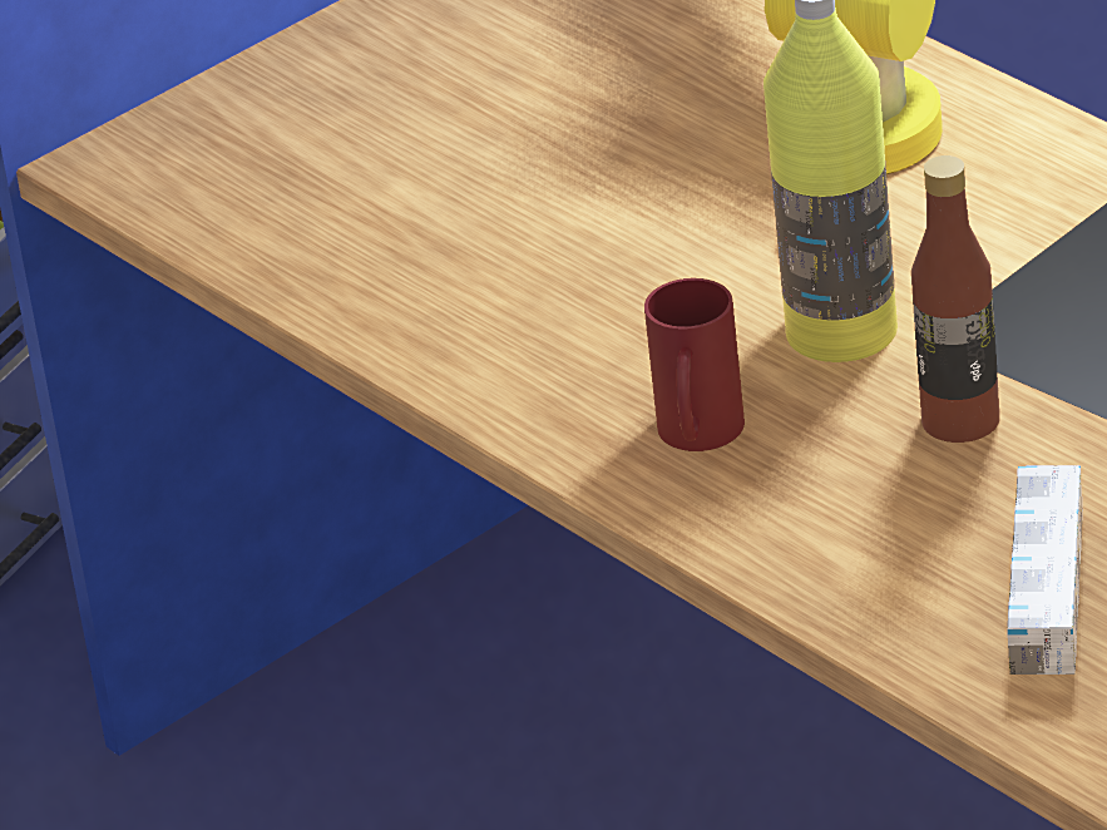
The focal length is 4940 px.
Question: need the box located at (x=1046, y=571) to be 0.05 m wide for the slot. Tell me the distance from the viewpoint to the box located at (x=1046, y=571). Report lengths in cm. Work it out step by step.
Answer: Physical size ~ 4.8 cm
Edge pixels: (1012, 568), (1078, 571)
Size in the image = sqrt((1078 - 1012)**2 + (571 - 568)**2) = 66 px
Distance = focal length * physical size / size in the image = 4940 * 4.8 / 66 = 359.3 cm
